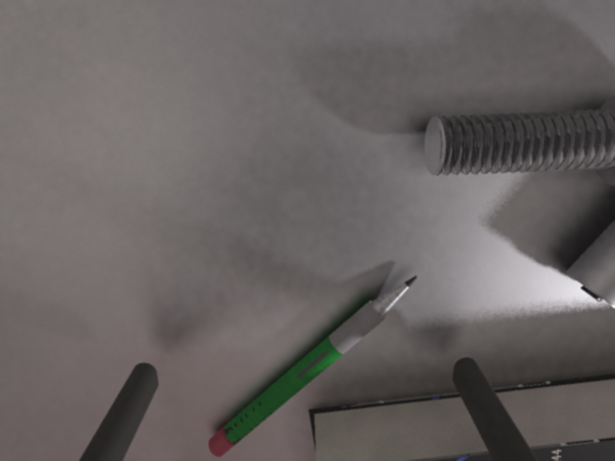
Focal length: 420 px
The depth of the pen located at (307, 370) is 140 mm.
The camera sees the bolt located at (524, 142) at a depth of 105 mm.
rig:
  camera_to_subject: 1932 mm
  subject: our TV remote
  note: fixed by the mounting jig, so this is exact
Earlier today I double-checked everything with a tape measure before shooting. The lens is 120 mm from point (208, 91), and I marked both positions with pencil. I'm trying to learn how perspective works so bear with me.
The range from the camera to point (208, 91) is 120 mm.
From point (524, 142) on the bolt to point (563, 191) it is 36 mm.
